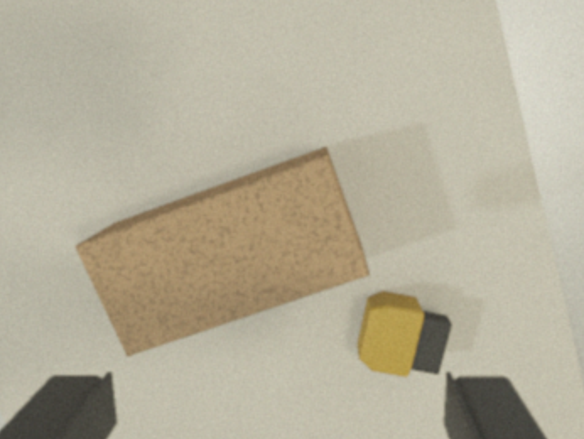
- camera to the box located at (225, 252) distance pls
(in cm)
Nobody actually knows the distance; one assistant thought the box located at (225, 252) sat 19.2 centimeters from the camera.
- ~17.9 cm
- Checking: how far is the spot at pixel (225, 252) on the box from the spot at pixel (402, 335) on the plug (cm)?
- ~7.9 cm
